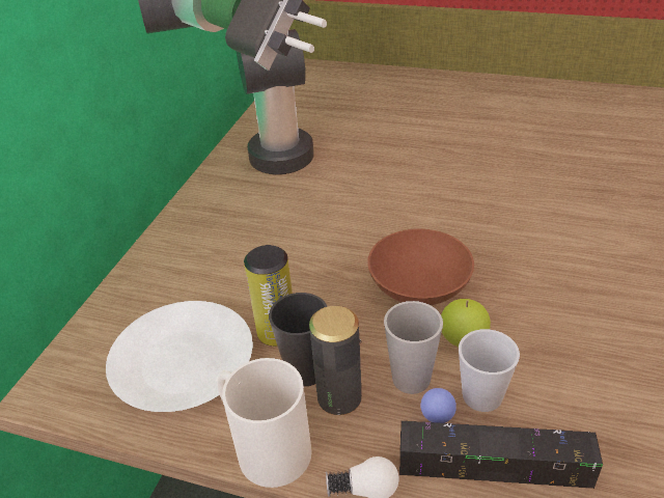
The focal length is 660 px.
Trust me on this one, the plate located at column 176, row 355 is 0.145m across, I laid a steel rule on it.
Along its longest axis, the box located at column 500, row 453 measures 0.16m.
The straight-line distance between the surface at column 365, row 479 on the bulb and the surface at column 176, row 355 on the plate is 0.251m.
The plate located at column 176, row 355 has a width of 0.145m.
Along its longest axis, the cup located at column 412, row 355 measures 0.087m.
